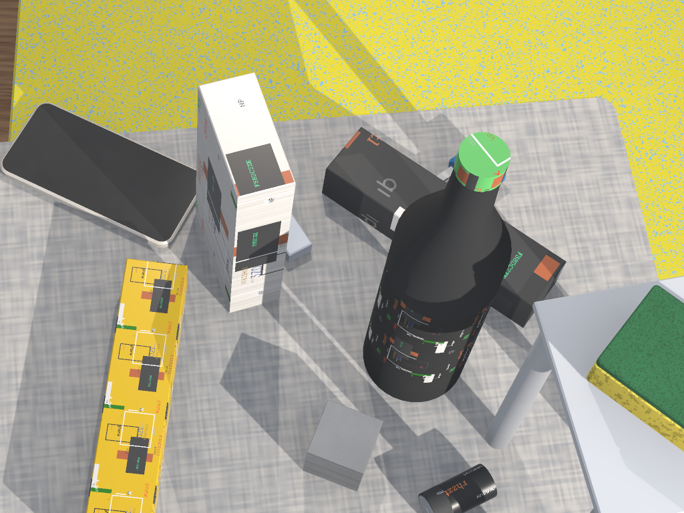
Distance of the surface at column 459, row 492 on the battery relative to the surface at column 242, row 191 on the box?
269 mm.
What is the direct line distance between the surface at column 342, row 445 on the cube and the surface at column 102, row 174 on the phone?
289 mm.
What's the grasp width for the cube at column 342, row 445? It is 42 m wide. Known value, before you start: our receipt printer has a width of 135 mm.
That 42 m doesn't fit this picture. I'd estimate 42 mm.
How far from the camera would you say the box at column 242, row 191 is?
991 mm.
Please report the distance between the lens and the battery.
1082 mm.
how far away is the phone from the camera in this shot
1185 mm.
